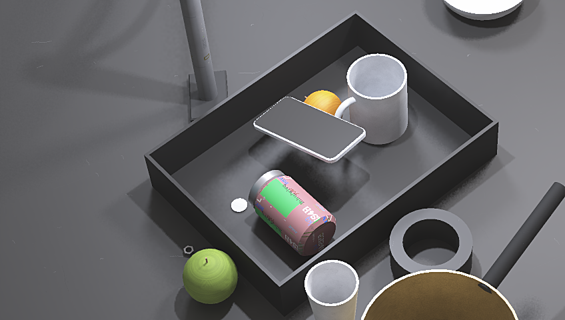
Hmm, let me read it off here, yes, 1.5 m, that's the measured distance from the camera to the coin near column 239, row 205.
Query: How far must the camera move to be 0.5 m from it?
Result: 1 m
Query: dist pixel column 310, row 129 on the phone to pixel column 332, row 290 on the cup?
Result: 0.2 m
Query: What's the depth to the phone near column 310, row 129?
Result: 1.5 m
